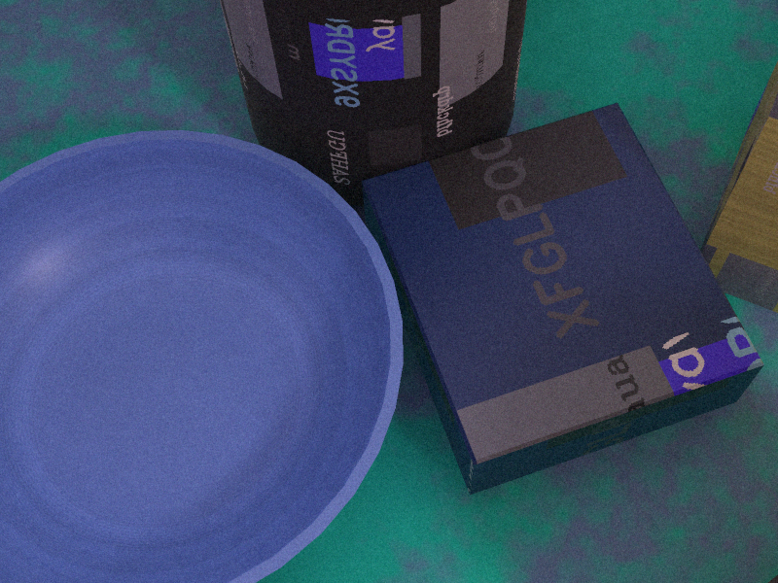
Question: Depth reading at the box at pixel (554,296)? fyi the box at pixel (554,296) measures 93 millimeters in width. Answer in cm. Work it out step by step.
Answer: Real size ≈ 9.3 cm (given)
Edge pixels: (412, 343), (692, 237)
Size in the image = √((692 − 412)² + (343 − 237)²) = 299 px
Focal length ≈ 1020 px
Depth = focal length × real size ÷ size in the image = 1020 × 9.3 ÷ 299 = 31.7 cm
